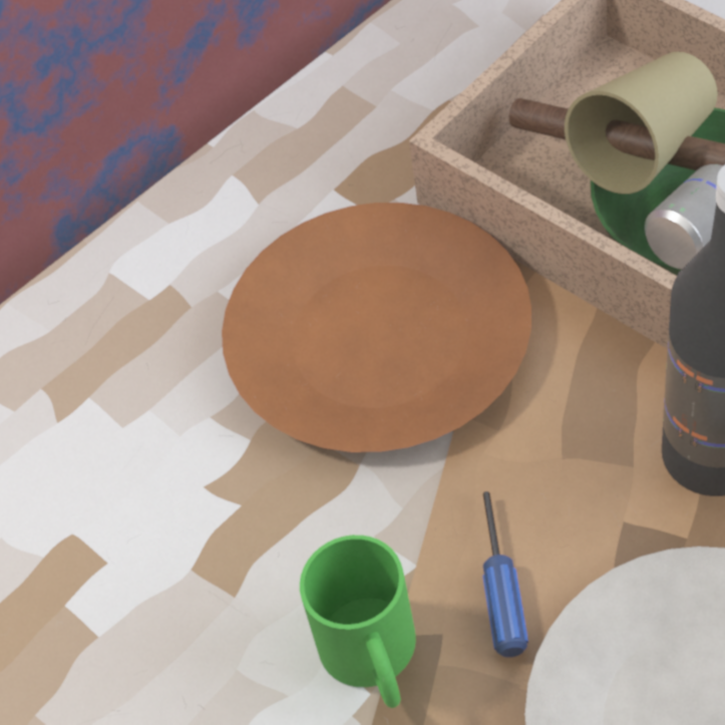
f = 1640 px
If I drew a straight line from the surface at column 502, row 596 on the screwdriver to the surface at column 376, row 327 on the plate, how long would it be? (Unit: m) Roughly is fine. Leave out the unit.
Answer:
0.26
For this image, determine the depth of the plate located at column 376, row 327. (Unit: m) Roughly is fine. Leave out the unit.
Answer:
1.26
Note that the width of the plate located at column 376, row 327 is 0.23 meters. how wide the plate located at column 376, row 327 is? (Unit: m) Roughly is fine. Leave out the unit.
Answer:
0.23
